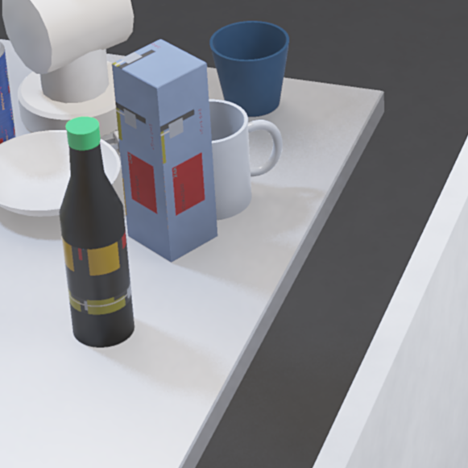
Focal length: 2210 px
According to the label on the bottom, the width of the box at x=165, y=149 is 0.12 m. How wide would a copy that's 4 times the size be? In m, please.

It works out to 0.48 m.

